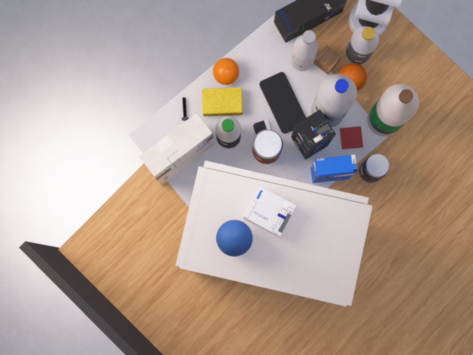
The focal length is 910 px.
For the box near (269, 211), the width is 0.08 metres.
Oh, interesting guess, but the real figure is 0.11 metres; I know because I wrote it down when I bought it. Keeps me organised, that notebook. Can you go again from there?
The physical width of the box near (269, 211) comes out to 0.11 metres.
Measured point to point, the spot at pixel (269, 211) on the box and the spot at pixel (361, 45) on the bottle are 0.81 metres apart.
